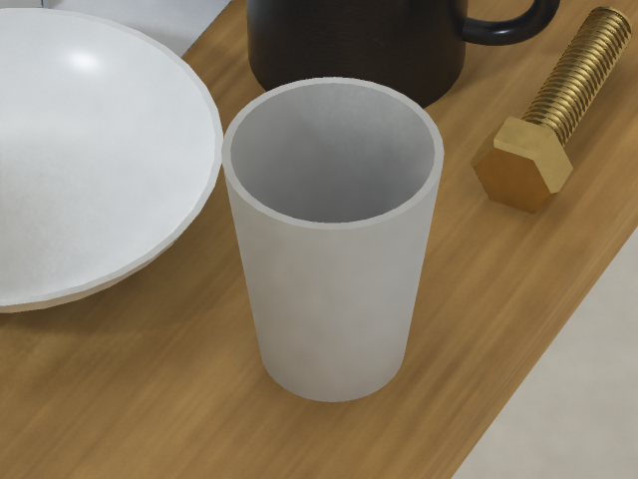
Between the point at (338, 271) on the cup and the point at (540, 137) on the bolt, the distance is 14 cm.
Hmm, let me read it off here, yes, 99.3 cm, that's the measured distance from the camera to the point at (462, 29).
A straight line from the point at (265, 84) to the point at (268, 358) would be 15.2 cm long.
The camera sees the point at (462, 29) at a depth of 99.3 cm.
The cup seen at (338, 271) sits 83 cm from the camera.
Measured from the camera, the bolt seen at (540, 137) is 93.8 cm away.
